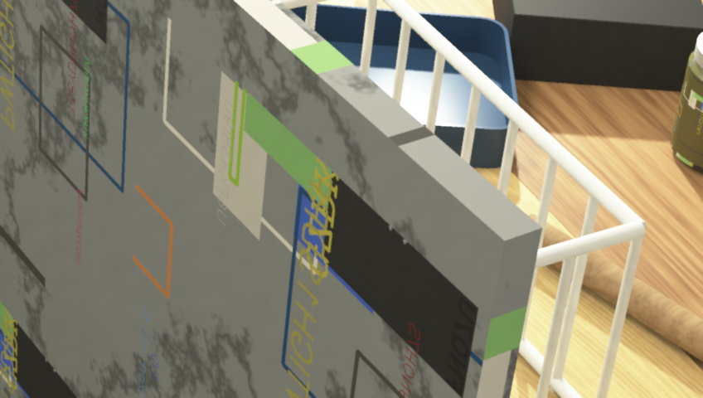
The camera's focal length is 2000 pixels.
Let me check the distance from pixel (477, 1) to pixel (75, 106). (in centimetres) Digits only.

71.9

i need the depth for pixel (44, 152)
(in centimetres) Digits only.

120.1

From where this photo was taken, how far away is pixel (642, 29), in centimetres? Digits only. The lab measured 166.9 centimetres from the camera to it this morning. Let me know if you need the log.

166.9

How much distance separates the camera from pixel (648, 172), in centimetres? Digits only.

160.2

